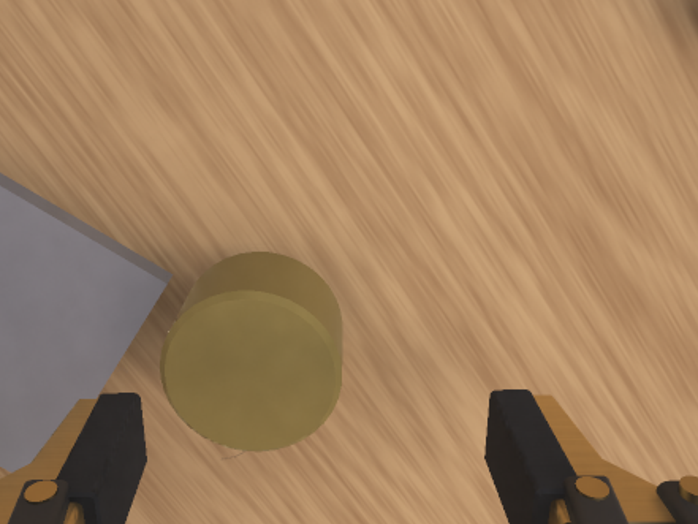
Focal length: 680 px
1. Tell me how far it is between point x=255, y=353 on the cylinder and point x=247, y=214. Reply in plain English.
It's about 35 mm.
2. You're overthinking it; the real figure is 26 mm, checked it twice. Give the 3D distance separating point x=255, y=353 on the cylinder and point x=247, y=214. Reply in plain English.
It comes to 26 mm.
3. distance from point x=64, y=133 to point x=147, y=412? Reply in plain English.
57 mm
